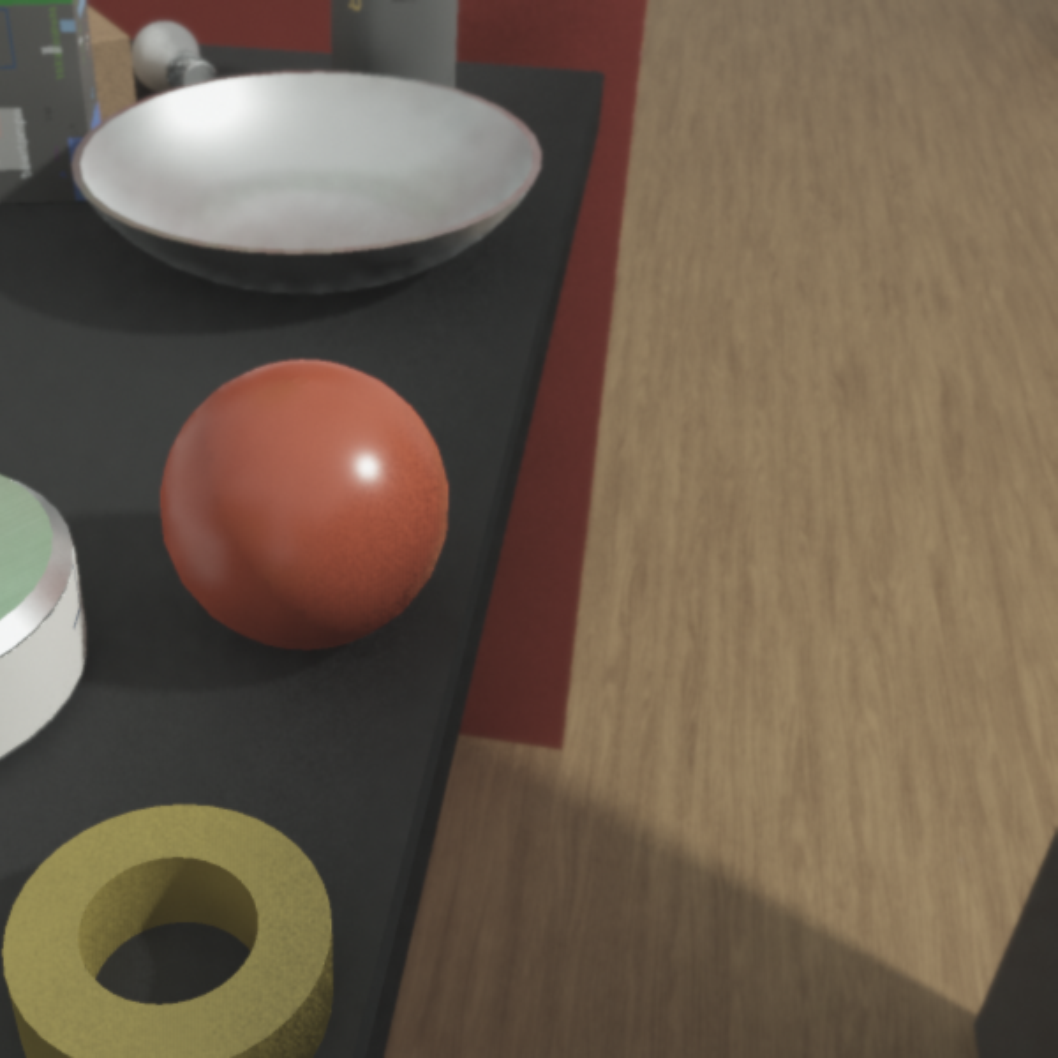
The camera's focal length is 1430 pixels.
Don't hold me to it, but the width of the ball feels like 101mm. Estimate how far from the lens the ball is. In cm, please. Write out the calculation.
Physical span ~ 6.3 cm
Edges: (161, 504), (447, 504)
Apparent span = 447 - 161 = 286 px
Depth = focal length * physical span / apparent span = 1430 * 6.3 / 286 = 31.5 cm
